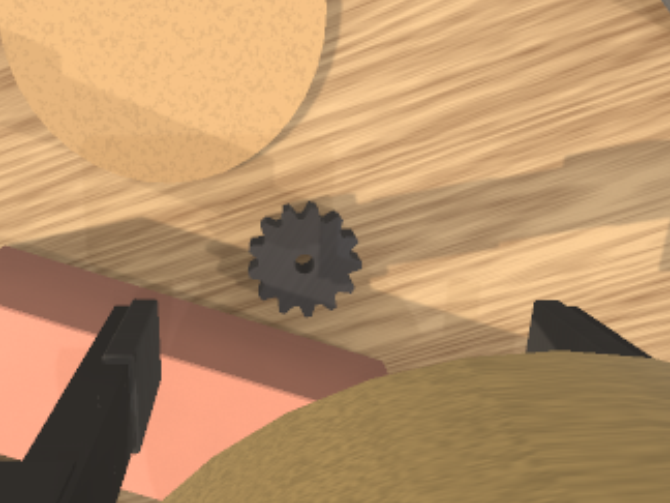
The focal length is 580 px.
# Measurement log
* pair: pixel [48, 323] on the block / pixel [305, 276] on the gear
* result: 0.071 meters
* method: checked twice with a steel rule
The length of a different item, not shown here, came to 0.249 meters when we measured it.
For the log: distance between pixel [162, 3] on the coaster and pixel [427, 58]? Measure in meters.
around 0.073 meters
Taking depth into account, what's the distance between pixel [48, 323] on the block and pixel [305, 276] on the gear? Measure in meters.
0.071 meters
